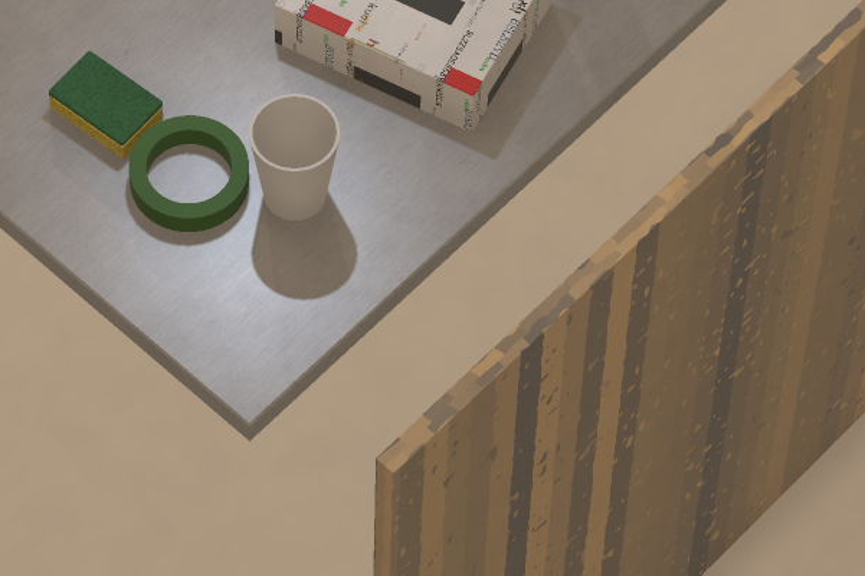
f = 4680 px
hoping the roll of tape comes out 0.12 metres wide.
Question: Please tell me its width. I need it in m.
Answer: About 0.1 metres.

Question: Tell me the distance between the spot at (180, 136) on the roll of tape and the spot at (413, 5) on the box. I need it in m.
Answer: Roughly 0.24 metres.

